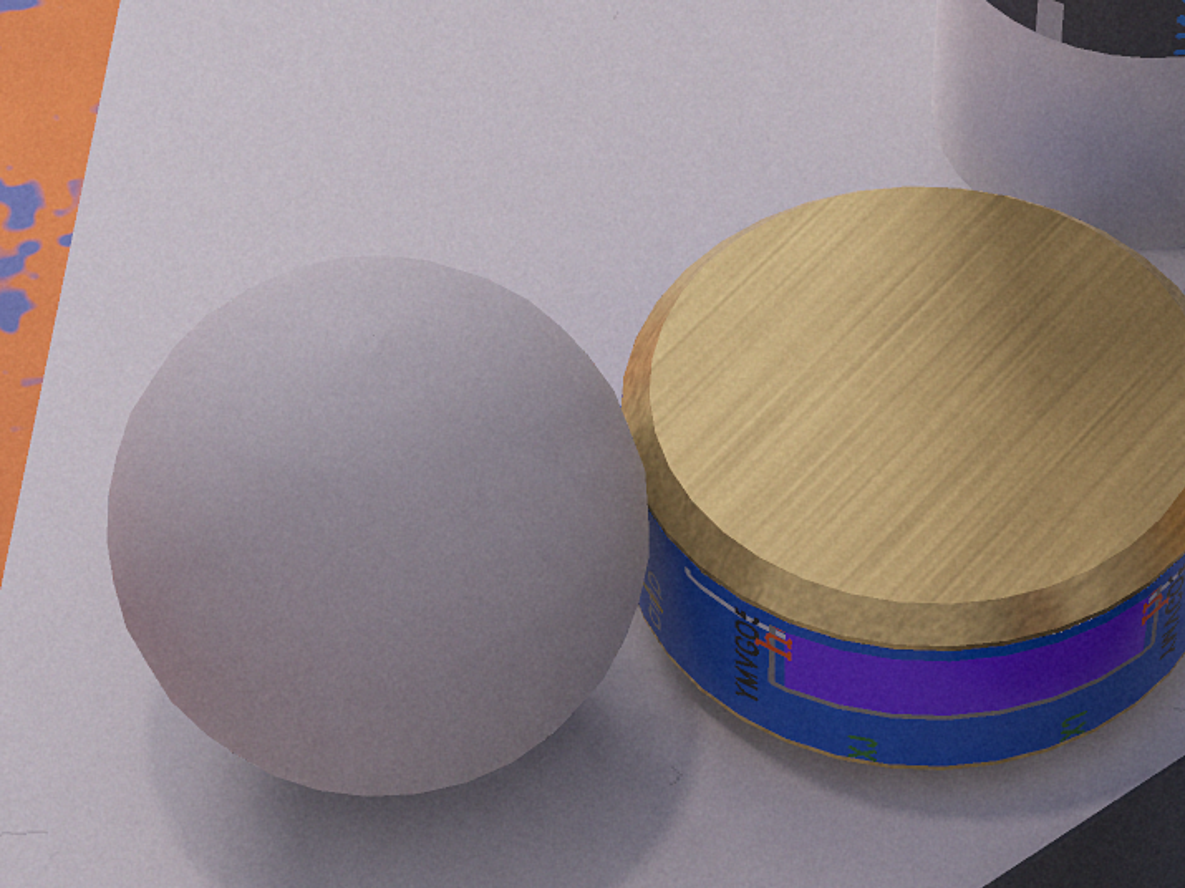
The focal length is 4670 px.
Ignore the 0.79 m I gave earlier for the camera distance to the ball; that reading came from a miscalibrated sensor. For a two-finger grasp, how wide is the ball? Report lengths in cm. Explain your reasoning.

Depth ≈ 61.1 cm
Opposite edges: (107, 535), (647, 515)
Size in pixels = √((647 − 107)² + (535 − 515)²) = 540 px
True size = depth × size in pixels / focal length = 61.1 × 540 / 4670 = 7.1 cm
